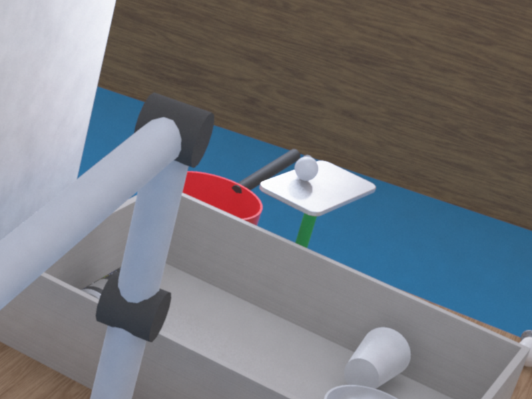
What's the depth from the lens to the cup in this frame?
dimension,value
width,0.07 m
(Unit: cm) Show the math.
Actual size ≈ 7.0 cm (as stated)
Edge pixels: (357, 347), (397, 374)
Apparent size = √((397 - 357)² + (374 - 347)²) = 48 px
Focal length ≈ 1360 px
Distance = focal length · actual size / apparent size = 1360 · 7.0 / 48 = 198.3 cm
